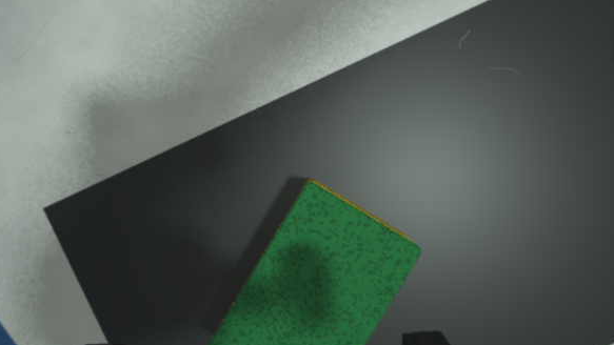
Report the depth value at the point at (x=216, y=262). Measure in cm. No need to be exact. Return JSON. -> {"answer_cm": 24}
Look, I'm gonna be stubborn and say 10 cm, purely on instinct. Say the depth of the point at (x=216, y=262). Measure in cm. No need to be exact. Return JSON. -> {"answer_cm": 24}
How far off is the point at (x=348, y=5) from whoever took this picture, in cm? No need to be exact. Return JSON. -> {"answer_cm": 23}
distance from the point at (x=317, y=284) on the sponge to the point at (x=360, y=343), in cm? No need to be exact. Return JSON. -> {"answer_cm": 4}
